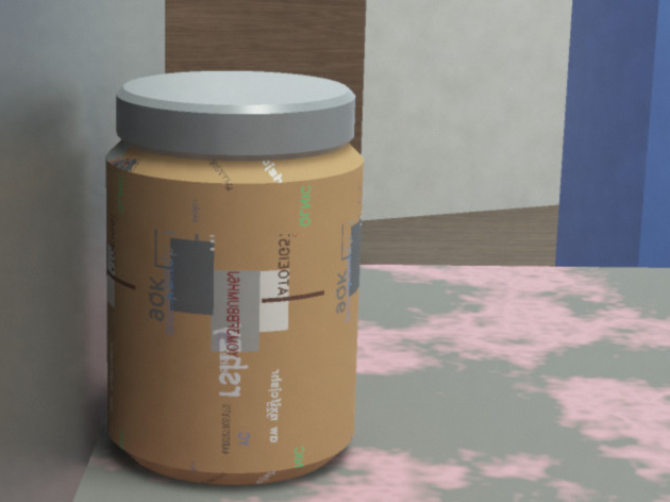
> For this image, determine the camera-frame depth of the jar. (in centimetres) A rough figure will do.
43
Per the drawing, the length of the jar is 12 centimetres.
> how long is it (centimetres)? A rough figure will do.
12
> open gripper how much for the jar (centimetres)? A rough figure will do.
7
